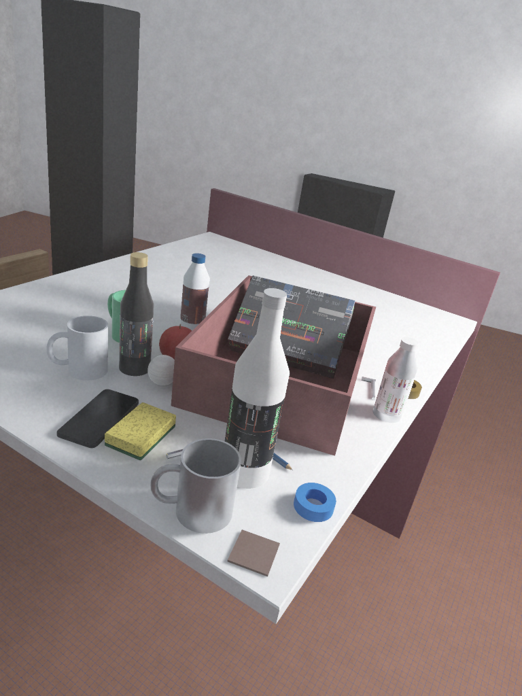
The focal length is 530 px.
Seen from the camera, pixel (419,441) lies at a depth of 174.3 centimeters.
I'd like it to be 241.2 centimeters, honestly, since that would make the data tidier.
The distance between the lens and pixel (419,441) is 174.3 centimeters.
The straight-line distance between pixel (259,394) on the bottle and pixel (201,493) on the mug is 14.7 centimeters.
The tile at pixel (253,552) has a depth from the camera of 69 centimeters.
